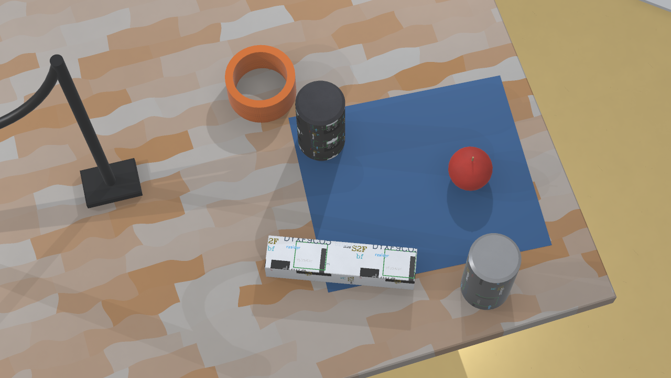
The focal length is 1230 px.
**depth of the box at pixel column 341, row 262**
Roughly 5.3 ft.

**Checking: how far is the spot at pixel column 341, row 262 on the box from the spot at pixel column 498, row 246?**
Roughly 0.7 ft.

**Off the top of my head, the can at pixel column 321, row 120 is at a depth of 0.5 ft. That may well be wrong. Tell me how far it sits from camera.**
Roughly 5.3 ft.

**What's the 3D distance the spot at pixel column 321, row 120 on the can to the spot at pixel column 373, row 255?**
Roughly 0.6 ft.

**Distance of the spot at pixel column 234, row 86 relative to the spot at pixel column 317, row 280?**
Roughly 1 ft.

